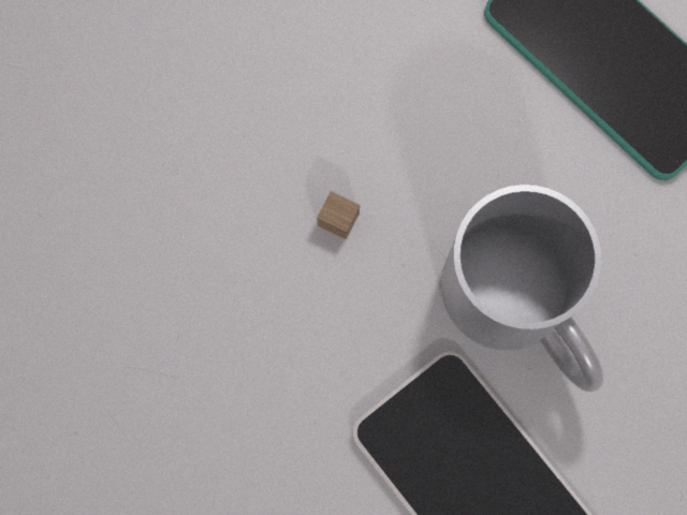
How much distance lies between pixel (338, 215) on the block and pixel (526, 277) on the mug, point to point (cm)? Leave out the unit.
10.8

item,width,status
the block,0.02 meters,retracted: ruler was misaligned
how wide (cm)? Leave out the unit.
1.9

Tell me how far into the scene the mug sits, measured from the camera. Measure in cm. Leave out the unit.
63.7

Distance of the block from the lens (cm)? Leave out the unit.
62.8

